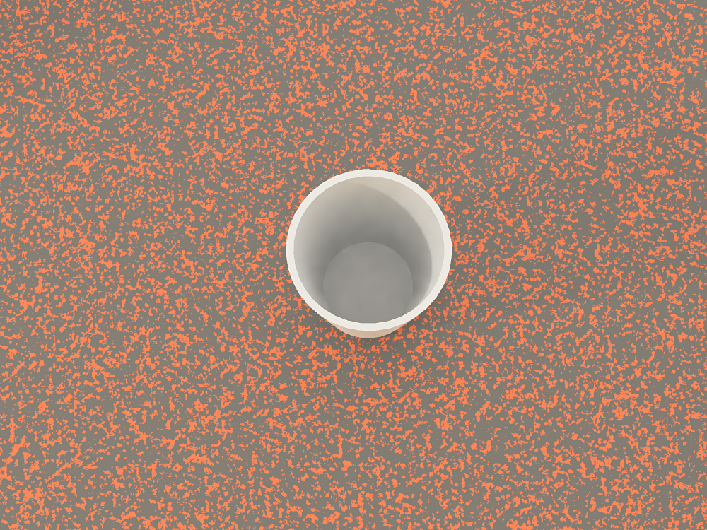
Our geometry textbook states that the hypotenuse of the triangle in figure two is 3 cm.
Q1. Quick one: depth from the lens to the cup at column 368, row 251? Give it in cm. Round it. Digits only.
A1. 66

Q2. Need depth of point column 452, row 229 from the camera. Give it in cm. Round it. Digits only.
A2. 67

